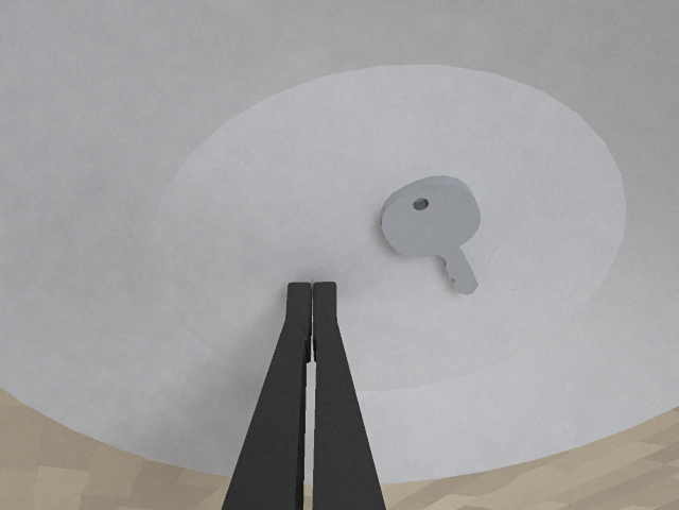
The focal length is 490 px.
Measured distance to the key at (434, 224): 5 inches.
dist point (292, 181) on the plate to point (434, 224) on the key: 1.5 inches
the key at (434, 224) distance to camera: 5 inches
